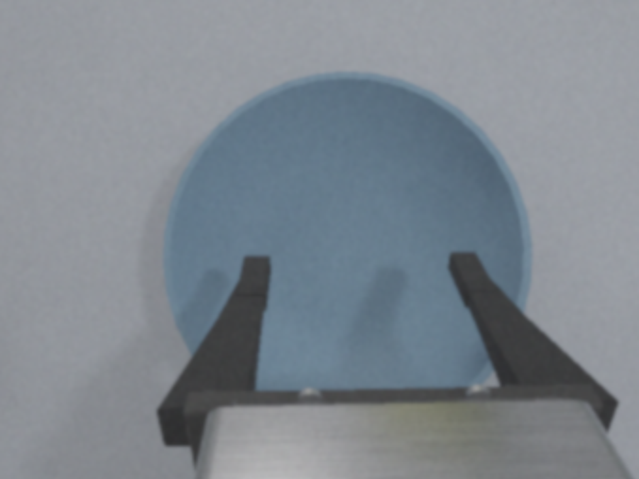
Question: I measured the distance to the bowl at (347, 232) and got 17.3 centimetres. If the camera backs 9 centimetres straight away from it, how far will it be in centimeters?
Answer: 26.3 centimetres

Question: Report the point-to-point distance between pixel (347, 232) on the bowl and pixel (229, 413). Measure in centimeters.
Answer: ~10.3 centimetres

